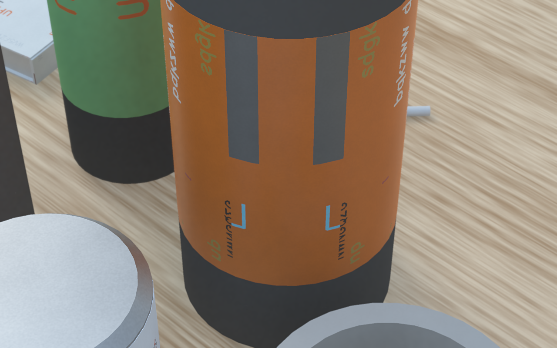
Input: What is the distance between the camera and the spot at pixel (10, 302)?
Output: About 33 centimetres from the camera.
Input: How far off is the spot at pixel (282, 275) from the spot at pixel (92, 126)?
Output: 13 centimetres or so.
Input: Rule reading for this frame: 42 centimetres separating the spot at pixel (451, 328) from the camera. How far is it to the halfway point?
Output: That comes to 21 centimetres.
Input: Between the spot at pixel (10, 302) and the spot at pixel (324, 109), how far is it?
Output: I get 12 centimetres.
